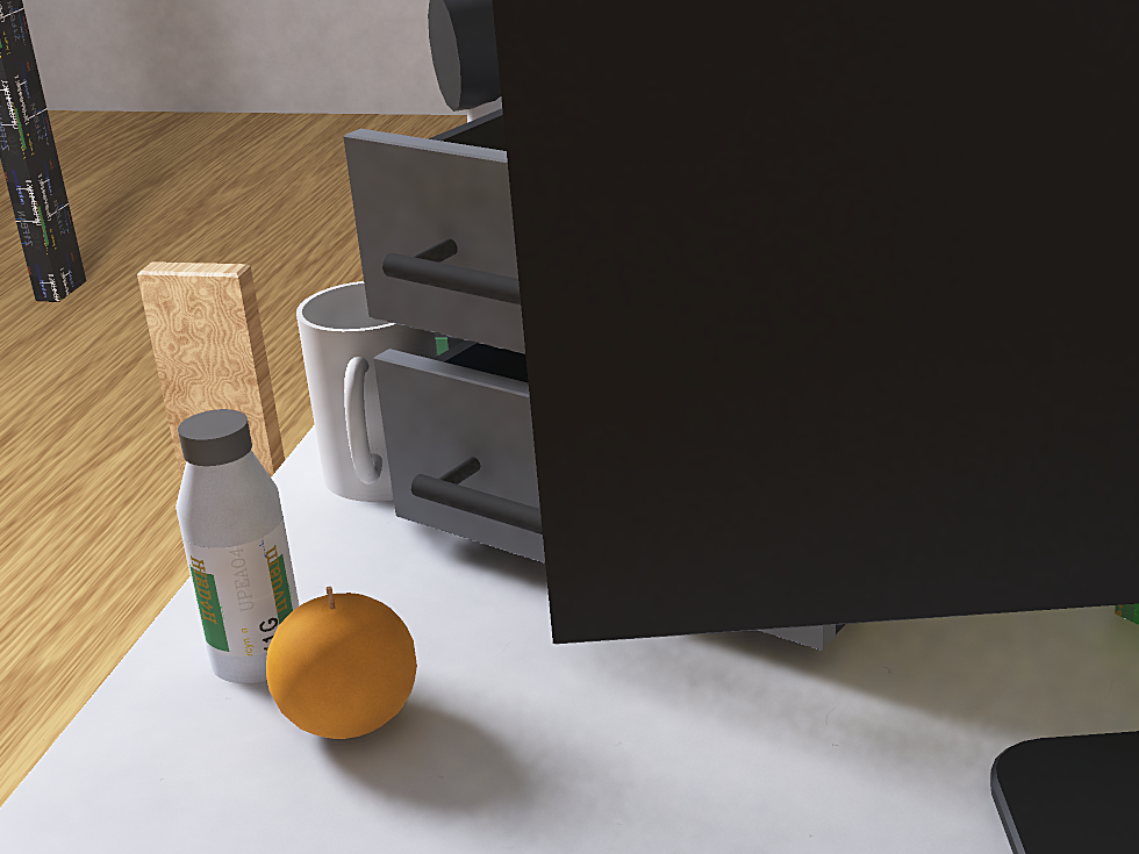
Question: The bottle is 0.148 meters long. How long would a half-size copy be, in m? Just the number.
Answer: 0.074

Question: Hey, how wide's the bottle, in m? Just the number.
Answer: 0.05

